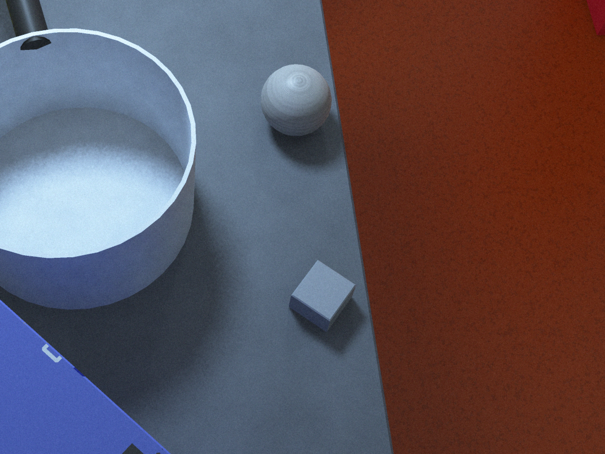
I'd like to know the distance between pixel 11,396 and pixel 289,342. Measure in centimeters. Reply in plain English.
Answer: The distance is about 33.4 centimetres.
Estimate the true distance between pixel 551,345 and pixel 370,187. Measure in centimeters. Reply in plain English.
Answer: Estimated: 39.7 centimetres.
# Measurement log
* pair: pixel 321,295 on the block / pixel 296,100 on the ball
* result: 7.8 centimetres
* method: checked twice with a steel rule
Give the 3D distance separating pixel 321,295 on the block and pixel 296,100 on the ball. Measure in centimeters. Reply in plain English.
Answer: The stated value is 7.8 centimetres.
